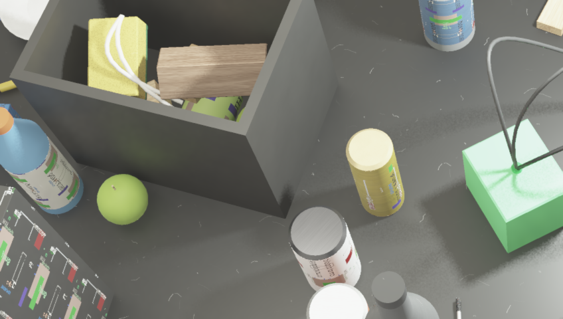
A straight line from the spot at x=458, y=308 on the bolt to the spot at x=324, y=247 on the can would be 0.6 feet long.
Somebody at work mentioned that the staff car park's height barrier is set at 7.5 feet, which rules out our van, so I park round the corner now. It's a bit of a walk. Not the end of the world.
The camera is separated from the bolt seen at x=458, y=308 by 4.2 feet.
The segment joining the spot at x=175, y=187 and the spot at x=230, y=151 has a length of 0.6 feet.
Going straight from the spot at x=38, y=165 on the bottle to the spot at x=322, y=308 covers 1.3 feet.
